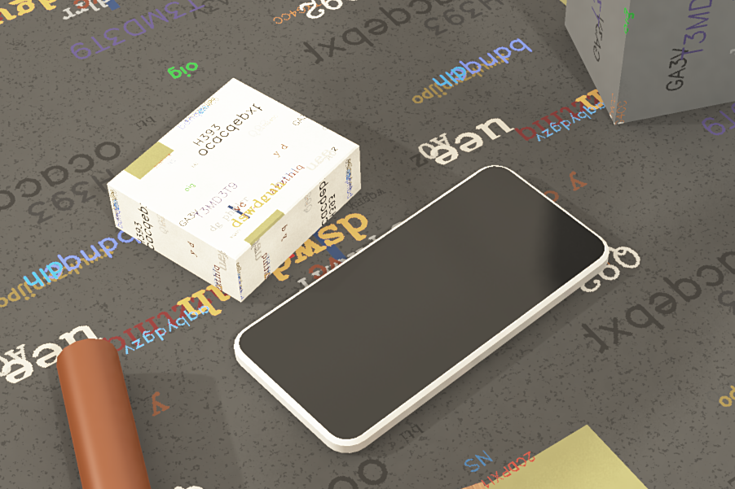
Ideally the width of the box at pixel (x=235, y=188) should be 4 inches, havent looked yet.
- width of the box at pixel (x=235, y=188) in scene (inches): 3
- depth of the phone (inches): 28
